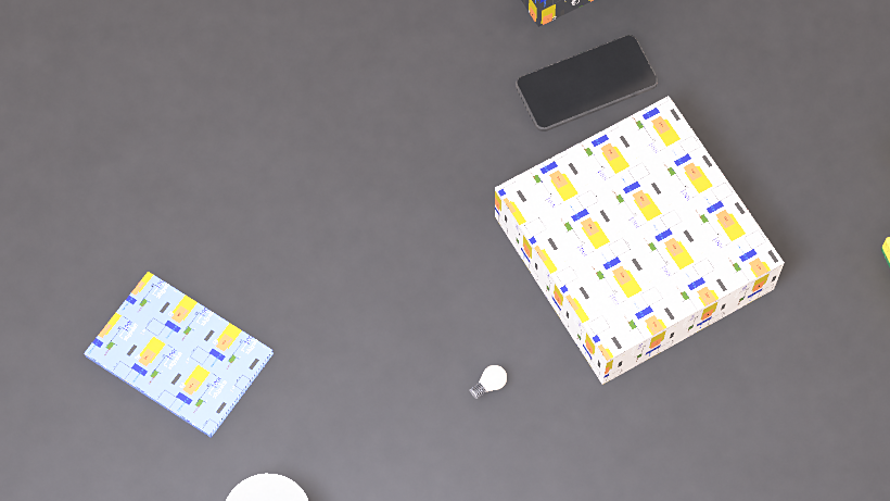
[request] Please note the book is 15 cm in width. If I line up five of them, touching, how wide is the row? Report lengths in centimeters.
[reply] 75
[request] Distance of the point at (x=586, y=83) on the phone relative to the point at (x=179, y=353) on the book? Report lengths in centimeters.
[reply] 71
